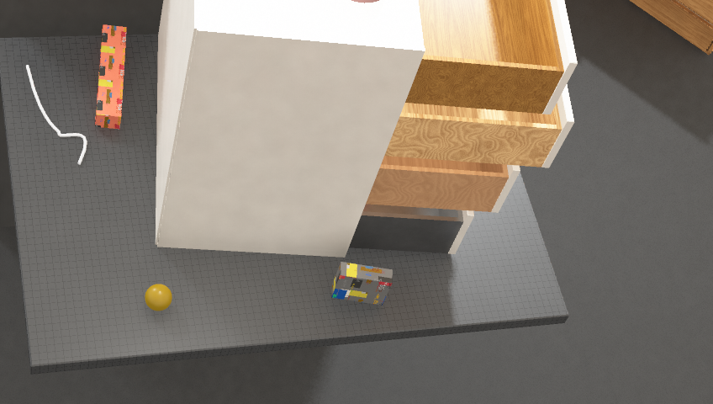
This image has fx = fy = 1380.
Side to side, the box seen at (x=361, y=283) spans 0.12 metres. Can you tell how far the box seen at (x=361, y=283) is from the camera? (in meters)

2.92 metres

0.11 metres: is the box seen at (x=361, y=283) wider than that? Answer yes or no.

Yes

